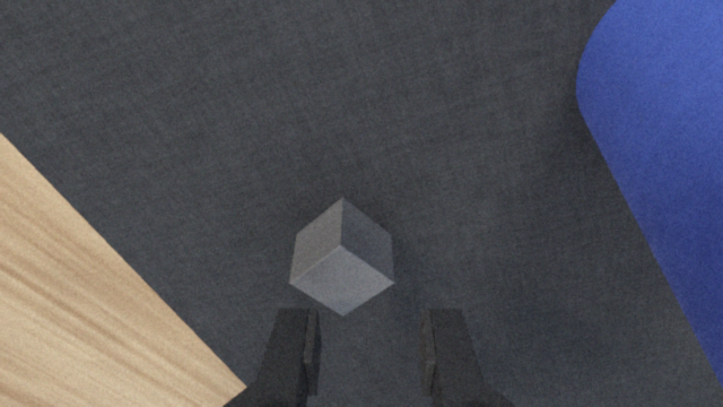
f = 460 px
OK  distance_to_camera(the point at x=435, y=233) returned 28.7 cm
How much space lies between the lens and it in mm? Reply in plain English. Measured from the camera, the point at x=435, y=233 is 287mm away.
